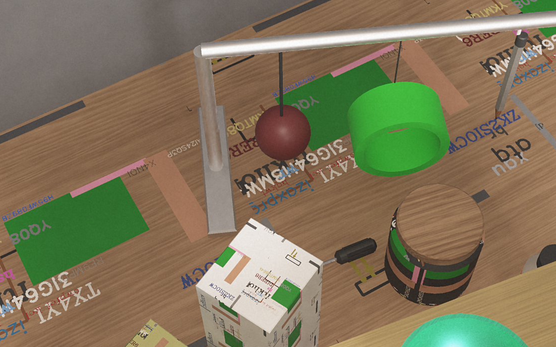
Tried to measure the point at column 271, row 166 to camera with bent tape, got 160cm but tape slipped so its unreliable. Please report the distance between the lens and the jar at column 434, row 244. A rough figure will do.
about 83cm
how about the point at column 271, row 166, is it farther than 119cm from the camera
no
